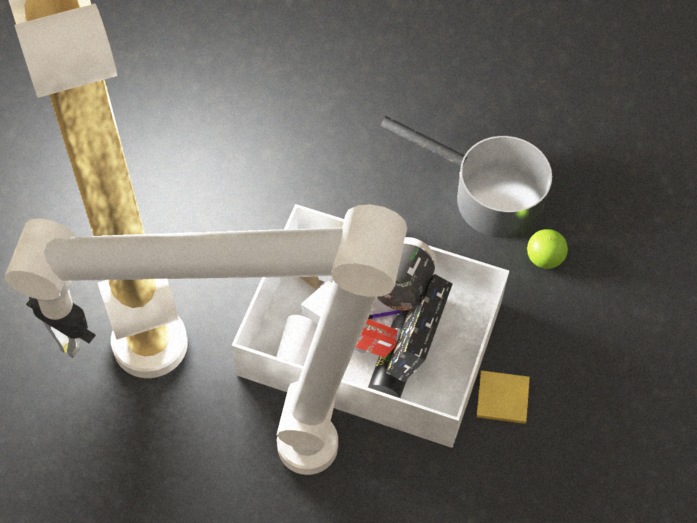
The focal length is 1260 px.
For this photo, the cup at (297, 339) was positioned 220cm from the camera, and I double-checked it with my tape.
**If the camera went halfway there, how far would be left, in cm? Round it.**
It works out to 110cm.

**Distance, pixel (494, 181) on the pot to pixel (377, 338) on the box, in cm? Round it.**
Straight line: 47cm.

